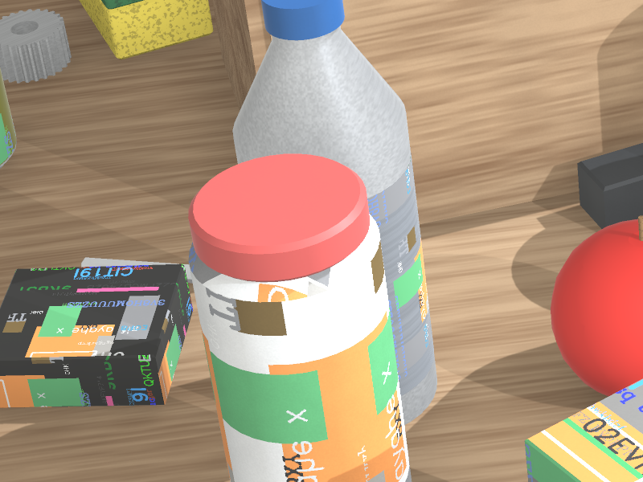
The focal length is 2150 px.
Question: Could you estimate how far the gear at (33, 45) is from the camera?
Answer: 114.7 cm

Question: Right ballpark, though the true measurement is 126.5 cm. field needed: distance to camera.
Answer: 126.5 cm

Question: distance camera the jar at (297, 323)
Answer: 81.2 cm

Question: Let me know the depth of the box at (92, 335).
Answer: 99.9 cm

